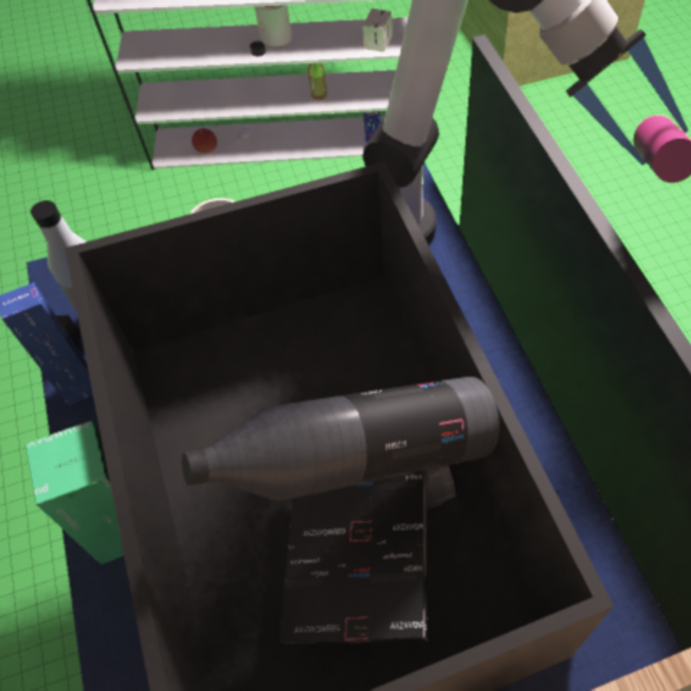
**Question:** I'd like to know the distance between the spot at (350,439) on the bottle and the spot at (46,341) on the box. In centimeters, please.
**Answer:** 45.4cm

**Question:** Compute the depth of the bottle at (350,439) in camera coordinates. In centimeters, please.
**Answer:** 72.6cm

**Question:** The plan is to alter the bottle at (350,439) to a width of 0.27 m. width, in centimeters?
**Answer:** 8.4cm

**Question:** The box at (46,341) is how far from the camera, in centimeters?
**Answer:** 94.5cm

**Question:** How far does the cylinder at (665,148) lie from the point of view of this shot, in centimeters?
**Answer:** 85.9cm

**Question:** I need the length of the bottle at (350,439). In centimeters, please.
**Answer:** 31.5cm

